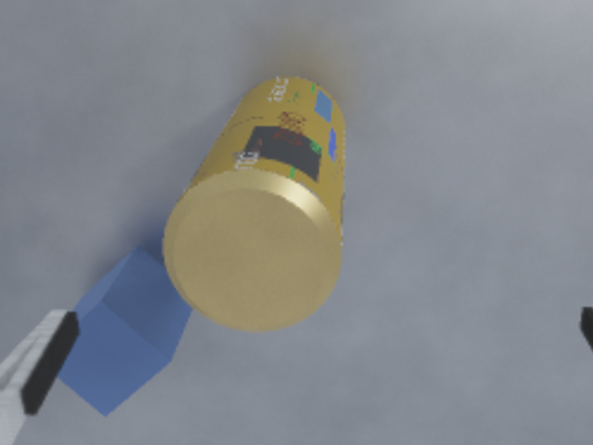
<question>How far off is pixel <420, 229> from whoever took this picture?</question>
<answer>Roughly 341 millimetres</answer>
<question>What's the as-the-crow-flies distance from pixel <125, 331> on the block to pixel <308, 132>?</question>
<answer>Roughly 131 millimetres</answer>
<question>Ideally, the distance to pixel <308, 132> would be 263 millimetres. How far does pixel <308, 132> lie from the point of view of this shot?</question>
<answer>Roughly 244 millimetres</answer>
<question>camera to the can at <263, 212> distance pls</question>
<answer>Roughly 197 millimetres</answer>
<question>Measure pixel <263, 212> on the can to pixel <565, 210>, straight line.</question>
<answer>Roughly 193 millimetres</answer>
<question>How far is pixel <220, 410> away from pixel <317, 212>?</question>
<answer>Roughly 228 millimetres</answer>
